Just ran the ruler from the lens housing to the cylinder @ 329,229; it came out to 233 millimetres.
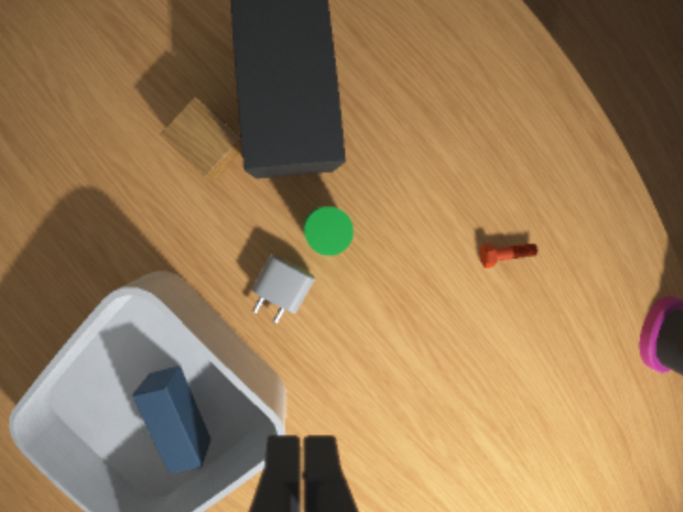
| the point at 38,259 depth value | 250 millimetres |
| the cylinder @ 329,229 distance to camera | 233 millimetres |
